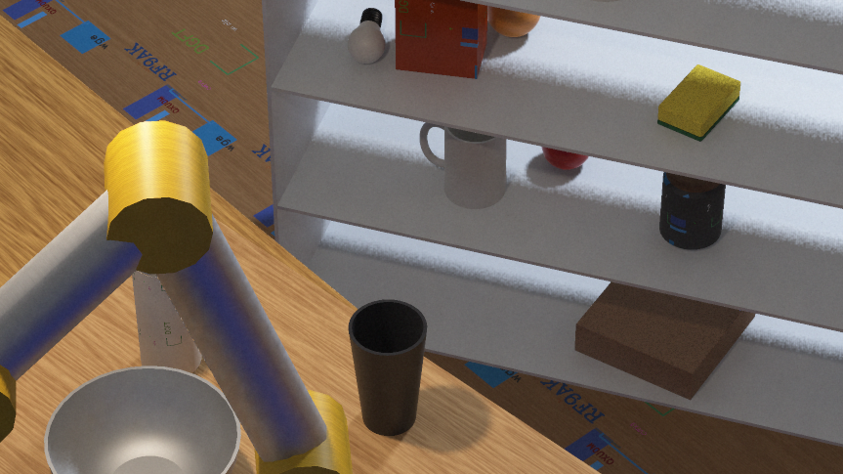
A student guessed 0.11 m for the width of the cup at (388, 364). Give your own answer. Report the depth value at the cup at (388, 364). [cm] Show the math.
Physical span ≈ 5.5 cm
Edges: (355, 367), (421, 367)
Span in pixels = 421 − 355 = 66 px
Focal length ≈ 2920 px
Depth = focal length × physical span / span in pixels = 2920 × 5.5 / 66 = 243.3 cm
